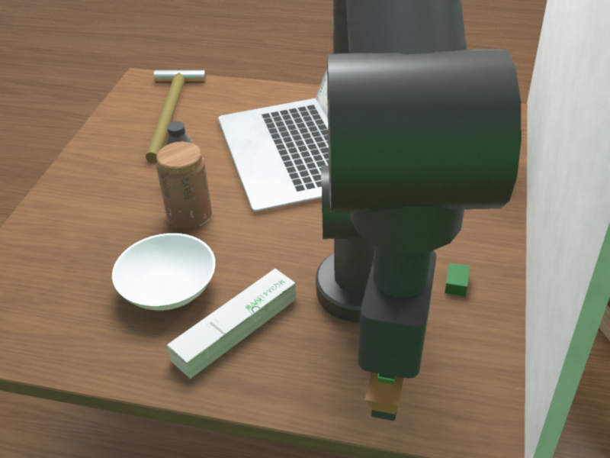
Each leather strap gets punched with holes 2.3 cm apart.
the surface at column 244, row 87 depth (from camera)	158 cm
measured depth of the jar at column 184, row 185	116.9 cm
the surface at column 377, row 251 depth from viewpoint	52.3 cm
